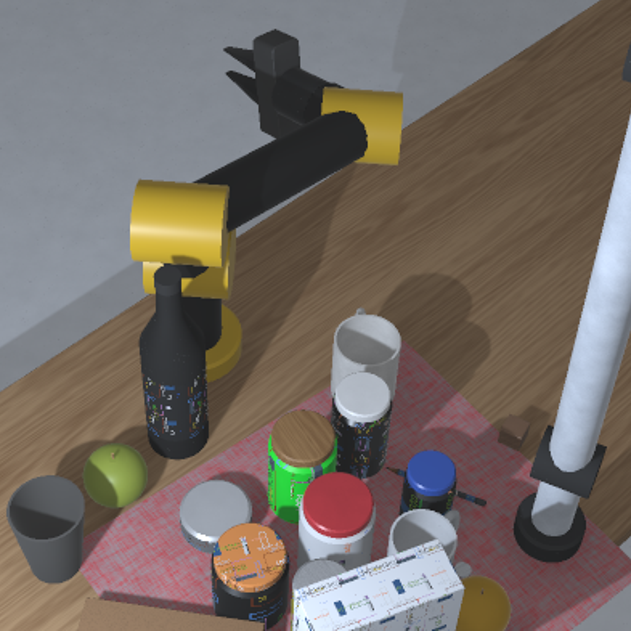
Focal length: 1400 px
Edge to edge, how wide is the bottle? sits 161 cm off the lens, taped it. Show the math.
Distance ≈ 161.0 cm (your figure)
Edge pixels: (142, 363), (204, 360)
Span in pixels = √((204 - 142)² + (363 - 360)²) = 62 px
True span = distance · span in pixels / focal length = 161.0 · 62 / 1400 = 7.1 cm
